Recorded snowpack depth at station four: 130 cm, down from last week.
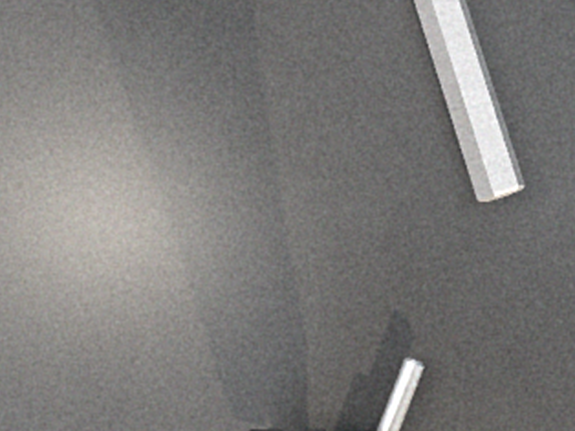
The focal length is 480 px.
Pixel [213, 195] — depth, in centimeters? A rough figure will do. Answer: 11
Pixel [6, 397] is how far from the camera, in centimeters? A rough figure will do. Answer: 11
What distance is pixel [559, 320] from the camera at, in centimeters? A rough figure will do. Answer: 9
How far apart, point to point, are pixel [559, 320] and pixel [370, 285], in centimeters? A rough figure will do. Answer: 4
